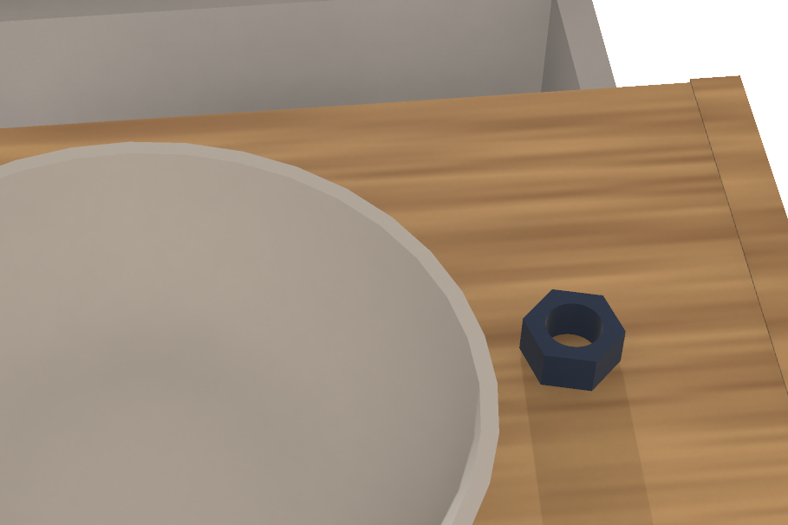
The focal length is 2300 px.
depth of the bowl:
408 millimetres
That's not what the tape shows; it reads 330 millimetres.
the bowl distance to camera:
330 millimetres
